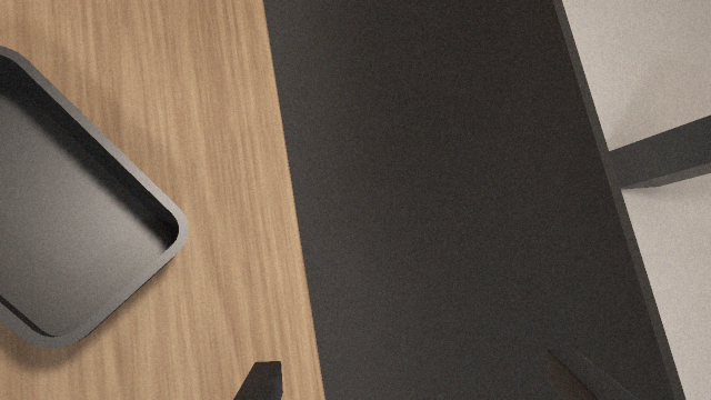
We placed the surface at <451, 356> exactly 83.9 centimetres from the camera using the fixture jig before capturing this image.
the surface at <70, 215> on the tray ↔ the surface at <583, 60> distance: 304.2 centimetres
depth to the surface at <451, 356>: 83.9 centimetres
